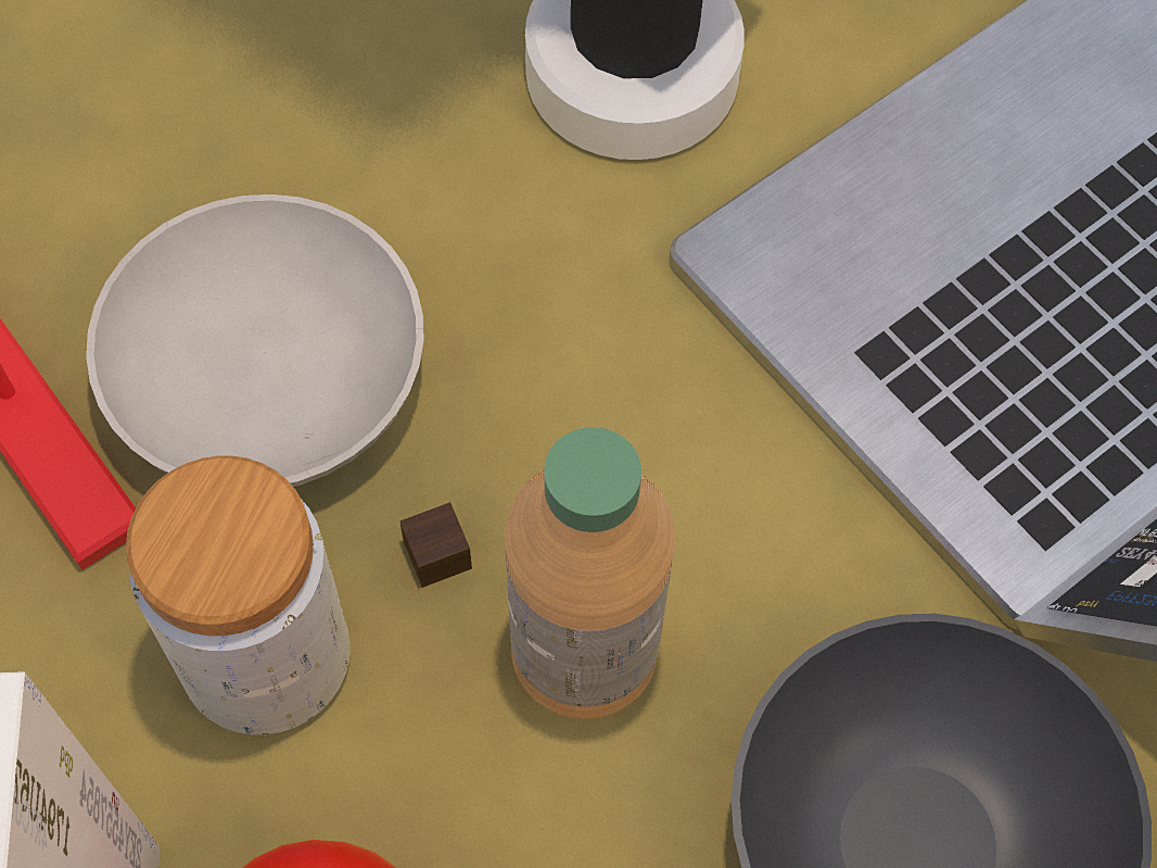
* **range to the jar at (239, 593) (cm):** 60.3
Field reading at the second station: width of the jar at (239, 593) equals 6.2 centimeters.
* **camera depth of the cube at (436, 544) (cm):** 72.2
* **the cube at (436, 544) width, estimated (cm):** 2.2
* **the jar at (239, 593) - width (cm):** 6.2
